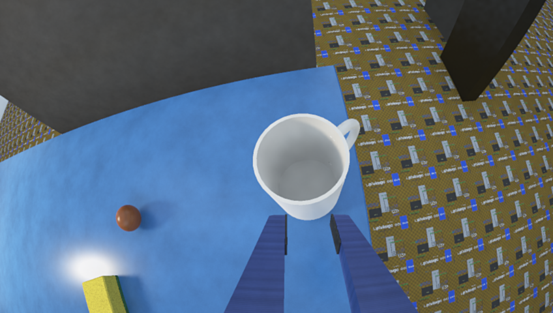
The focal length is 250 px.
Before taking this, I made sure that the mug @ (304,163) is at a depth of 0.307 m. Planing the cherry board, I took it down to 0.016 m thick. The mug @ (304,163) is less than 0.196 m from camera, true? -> nope
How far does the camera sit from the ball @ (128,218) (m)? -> 0.29 m
